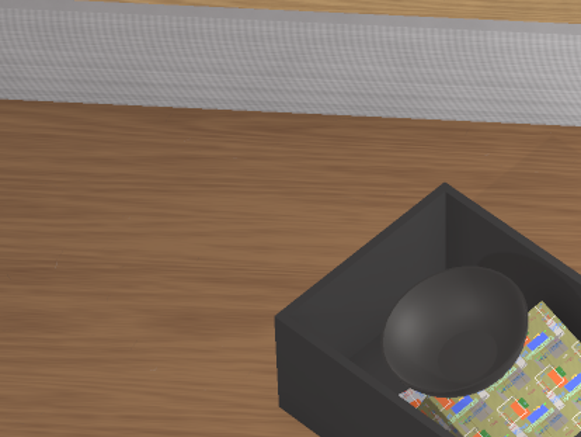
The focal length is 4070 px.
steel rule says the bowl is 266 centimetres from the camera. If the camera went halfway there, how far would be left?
It works out to 133 centimetres.
